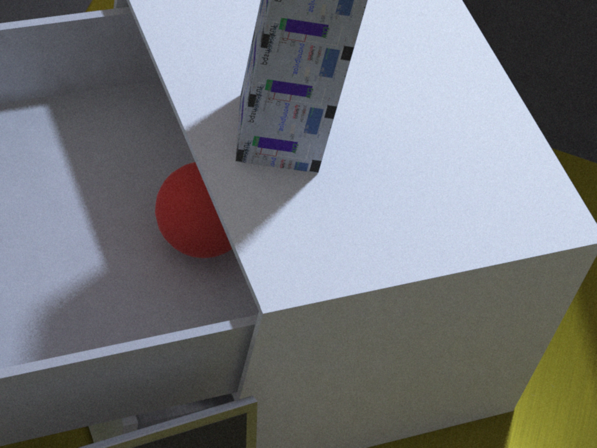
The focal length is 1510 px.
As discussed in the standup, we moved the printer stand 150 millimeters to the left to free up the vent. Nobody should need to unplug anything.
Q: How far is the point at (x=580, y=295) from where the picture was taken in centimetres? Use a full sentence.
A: The depth of the point at (x=580, y=295) is 152.9 cm.
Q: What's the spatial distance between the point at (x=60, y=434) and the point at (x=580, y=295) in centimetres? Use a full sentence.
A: The direct distance between the point at (x=60, y=434) and the point at (x=580, y=295) works out to 54.6 cm.
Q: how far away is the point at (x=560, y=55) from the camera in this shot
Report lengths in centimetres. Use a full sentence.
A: The camera is separated from the point at (x=560, y=55) by 188.6 cm.
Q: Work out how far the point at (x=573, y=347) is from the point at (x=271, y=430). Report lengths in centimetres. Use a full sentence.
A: Measured point to point, the point at (x=573, y=347) and the point at (x=271, y=430) are 36.4 cm apart.
